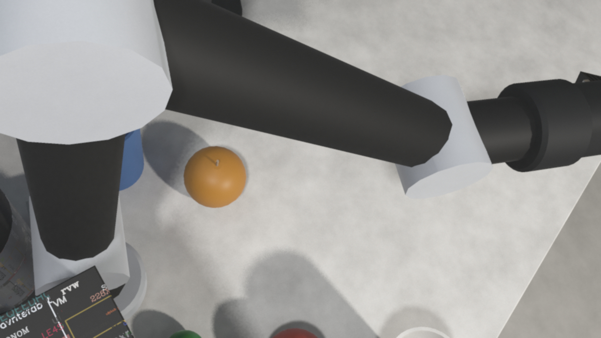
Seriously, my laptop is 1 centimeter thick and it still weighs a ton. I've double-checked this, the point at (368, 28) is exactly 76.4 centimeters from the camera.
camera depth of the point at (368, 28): 76.4 centimeters.
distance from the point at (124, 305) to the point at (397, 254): 29.8 centimeters.
